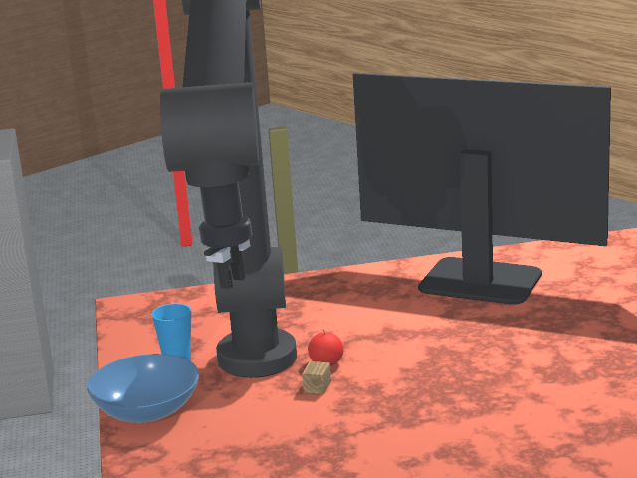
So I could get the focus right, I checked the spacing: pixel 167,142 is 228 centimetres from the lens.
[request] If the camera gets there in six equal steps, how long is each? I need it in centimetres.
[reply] 38
